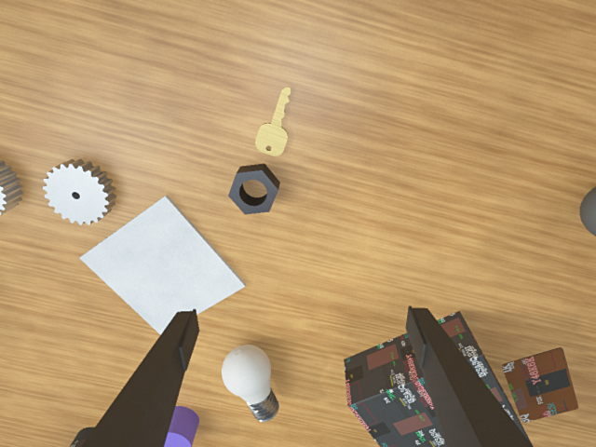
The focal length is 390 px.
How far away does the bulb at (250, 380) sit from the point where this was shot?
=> 32.5 centimetres
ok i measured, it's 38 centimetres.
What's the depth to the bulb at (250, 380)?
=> 38 centimetres
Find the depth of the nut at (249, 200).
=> 33.7 centimetres
